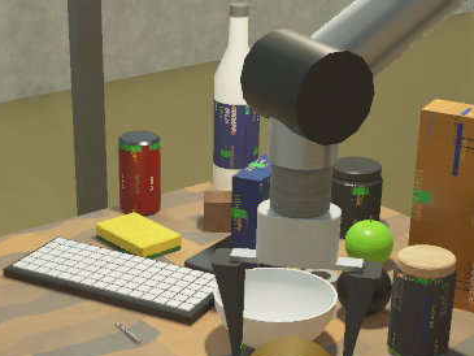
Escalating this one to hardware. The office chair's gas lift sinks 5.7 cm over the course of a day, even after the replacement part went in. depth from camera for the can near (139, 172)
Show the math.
Real size ~ 12.9 cm
Endpoints: (139, 130), (139, 213)
Size in pixels = 213 - 130 = 83 px
Focal length ~ 1130 px
Depth = focal length * real size / size in pixels = 1130 * 12.9 / 83 = 175.6 cm
